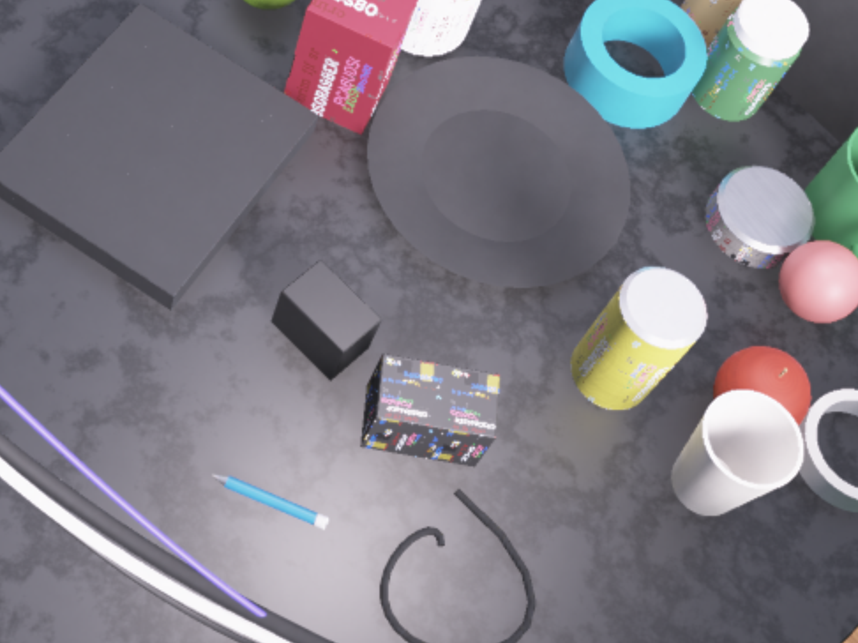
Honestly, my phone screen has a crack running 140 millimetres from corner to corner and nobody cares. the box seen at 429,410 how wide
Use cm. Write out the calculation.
Distance from the camera: about 112.0 cm
Endpoints: (366, 399), (495, 421)
Span in the image = sqrt((495 - 366)^2 + (421 - 399)^2) = 131 px
Focal length: about 1540 px
Physical span = distance from the camera * span in the image / focal length = 112.0 * 131 / 1540 = 9.5 cm
